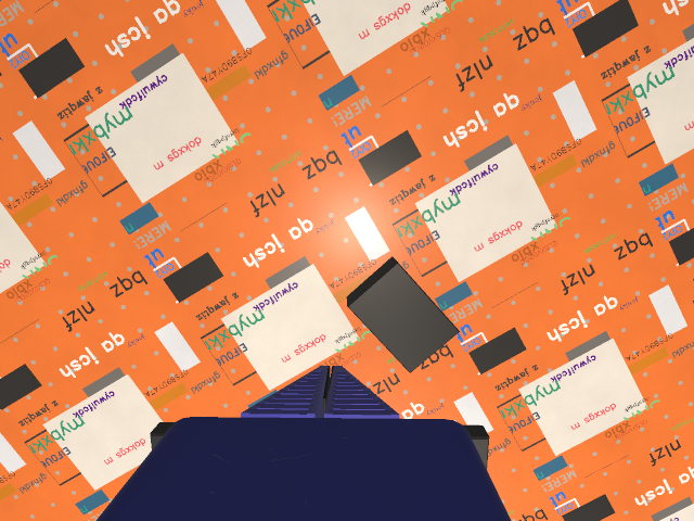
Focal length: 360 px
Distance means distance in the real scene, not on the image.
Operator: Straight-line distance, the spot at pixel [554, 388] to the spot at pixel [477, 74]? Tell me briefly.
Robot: Around 9.3 inches, point to point.
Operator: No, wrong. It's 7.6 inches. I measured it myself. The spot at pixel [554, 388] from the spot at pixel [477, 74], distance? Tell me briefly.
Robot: Straight line: 7.6 inches.
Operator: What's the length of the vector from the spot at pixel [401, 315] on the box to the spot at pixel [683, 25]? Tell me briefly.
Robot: Straight line: 8.6 inches.
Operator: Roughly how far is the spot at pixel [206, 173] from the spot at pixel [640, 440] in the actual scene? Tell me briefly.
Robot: Straight line: 12.5 inches.
